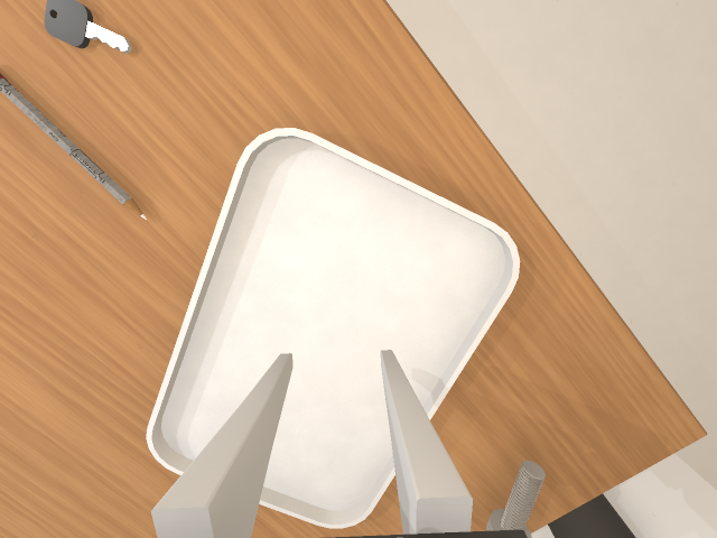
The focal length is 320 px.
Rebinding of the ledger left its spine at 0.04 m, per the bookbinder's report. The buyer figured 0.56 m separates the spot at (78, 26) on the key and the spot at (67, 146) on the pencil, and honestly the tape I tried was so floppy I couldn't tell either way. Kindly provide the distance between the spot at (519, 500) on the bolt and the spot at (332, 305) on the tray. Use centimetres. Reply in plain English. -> Taking depth into account, the spot at (519, 500) on the bolt and the spot at (332, 305) on the tray are 19.8 cm apart.
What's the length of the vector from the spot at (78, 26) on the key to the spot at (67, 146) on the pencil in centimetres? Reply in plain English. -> In the real scene, the spot at (78, 26) on the key and the spot at (67, 146) on the pencil are separated by 6.4 cm, point to point.
